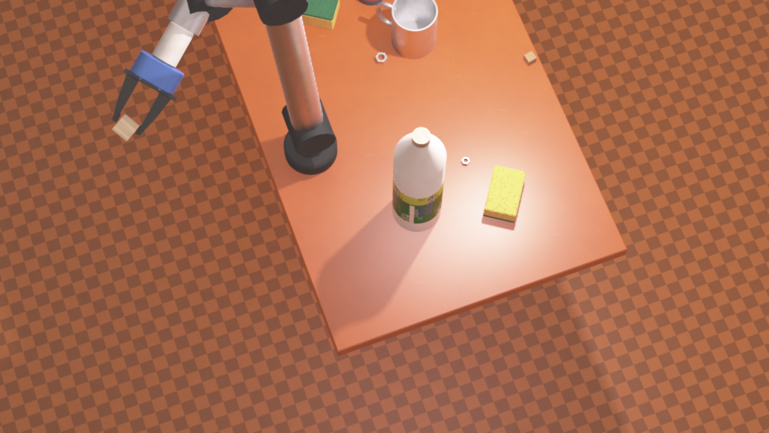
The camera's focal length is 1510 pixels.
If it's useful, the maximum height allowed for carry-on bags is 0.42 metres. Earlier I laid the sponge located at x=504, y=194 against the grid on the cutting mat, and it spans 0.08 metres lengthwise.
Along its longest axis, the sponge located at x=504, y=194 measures 0.08 metres.
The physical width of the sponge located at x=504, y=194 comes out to 0.05 metres.
